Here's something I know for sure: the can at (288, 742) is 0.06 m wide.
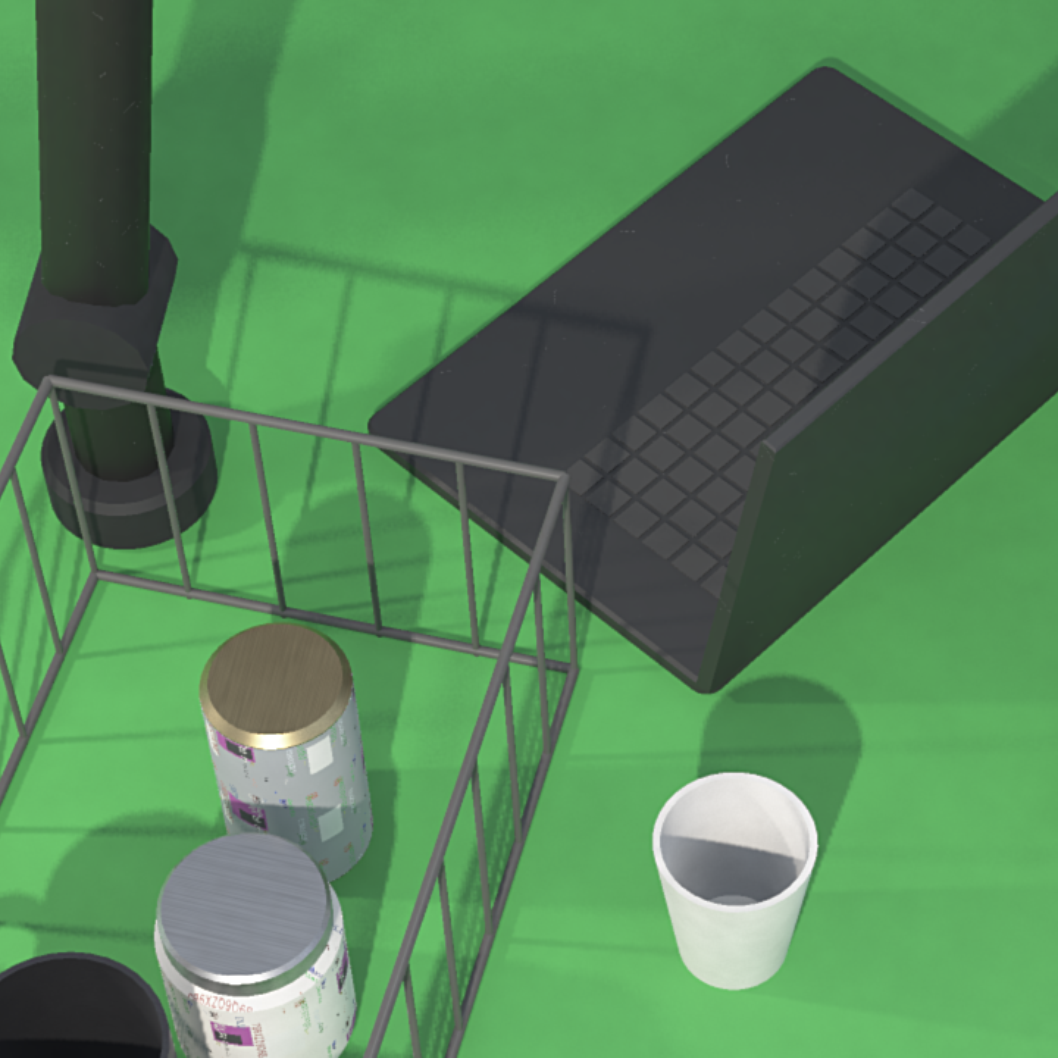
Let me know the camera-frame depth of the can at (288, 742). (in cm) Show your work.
Real size = 6.0 cm (given)
Opposite edges: (213, 765), (362, 743)
Apparent size = √((362 − 213)² + (765 − 743)²) = 151 px
Focal length ≈ 3310 px
Distance = focal length × real size ÷ apparent size = 3310 × 6.0 ÷ 151 = 131.5 cm
